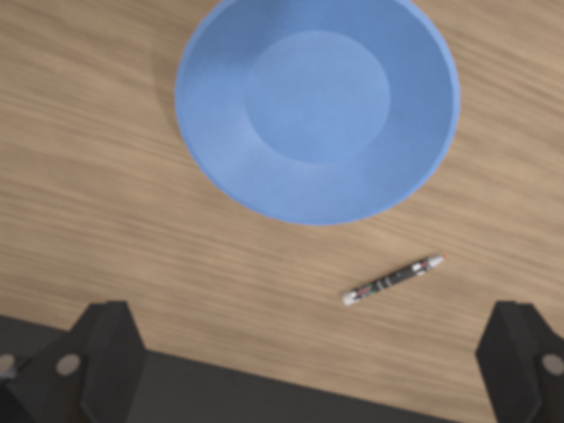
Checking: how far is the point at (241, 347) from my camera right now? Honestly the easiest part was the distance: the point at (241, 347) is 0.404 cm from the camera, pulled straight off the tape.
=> I think there's been a mix-up: it looks like 0.404 meters, not 0.404 cm.
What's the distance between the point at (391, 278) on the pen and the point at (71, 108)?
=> 0.235 meters
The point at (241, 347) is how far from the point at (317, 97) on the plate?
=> 0.262 meters
